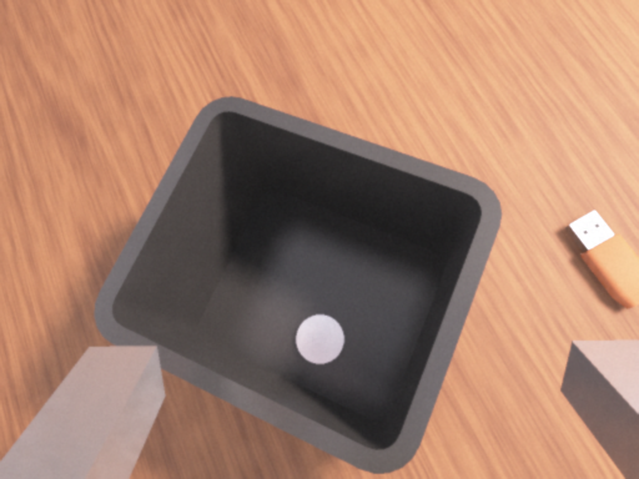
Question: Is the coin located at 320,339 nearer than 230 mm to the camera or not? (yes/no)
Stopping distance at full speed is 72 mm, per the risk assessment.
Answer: yes

